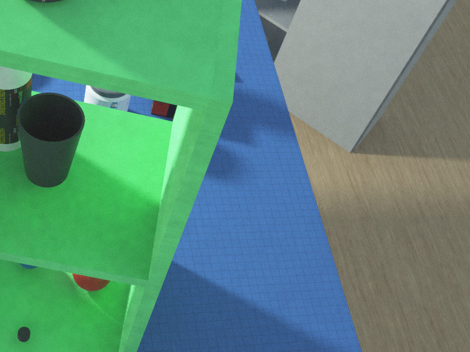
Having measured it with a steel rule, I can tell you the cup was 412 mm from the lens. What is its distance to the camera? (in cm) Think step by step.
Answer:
Depth ≈ 41.2 cm (as stated)
So the depth is 41.2 cm.
